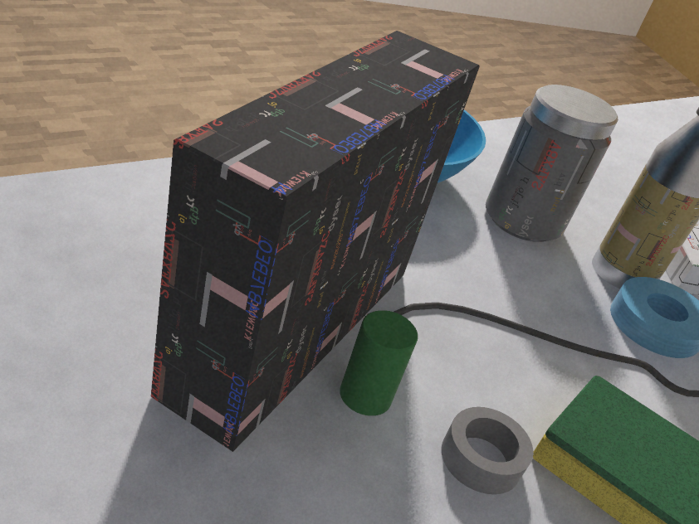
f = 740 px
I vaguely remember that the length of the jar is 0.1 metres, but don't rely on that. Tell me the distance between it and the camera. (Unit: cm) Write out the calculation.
True span ≈ 12.8 cm
Edge pixels: (520, 238), (582, 90)
Apparent span = √((582 − 520)² + (238 − 90)²) = 160 px
Distance = focal length × true span / apparent span = 740 × 12.8 / 160 = 59.2 cm
